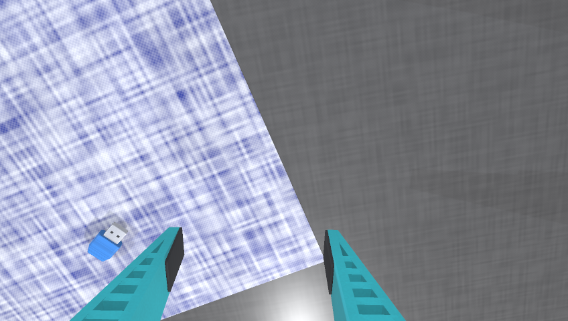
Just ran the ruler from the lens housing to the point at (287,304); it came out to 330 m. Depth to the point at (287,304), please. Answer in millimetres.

I think there's been a mix-up: it looks like 330 mm, not 330 m.

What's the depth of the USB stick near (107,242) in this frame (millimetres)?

290 mm.

